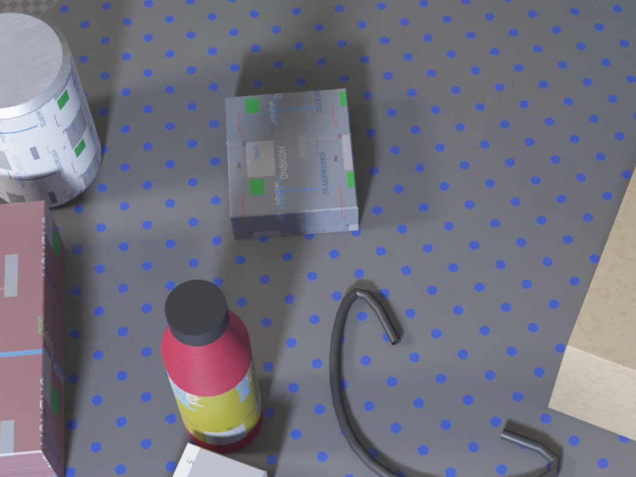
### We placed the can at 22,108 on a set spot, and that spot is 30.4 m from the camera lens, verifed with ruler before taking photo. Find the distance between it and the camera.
Roughly 30.4 inches. The 30.4 m figure must have the wrong number or unit.

